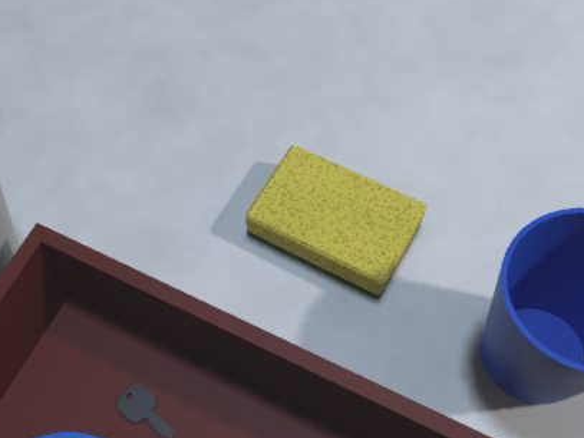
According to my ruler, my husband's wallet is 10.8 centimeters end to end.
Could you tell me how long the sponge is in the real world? 10 centimeters
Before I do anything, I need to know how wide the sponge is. 6.9 centimeters
